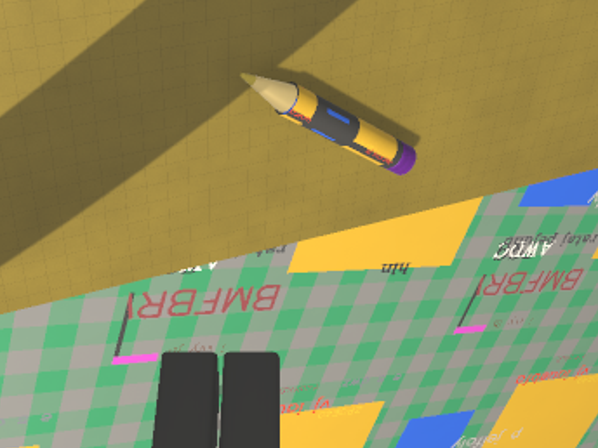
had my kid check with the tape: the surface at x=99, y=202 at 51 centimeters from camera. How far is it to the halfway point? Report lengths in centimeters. 25.5 centimetres
